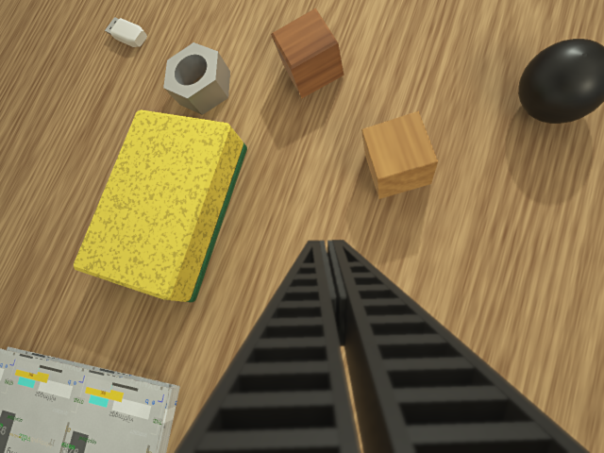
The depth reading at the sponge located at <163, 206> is 8.1 inches.
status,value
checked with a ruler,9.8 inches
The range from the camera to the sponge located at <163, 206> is 9.8 inches.
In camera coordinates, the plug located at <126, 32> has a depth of 13.4 inches.
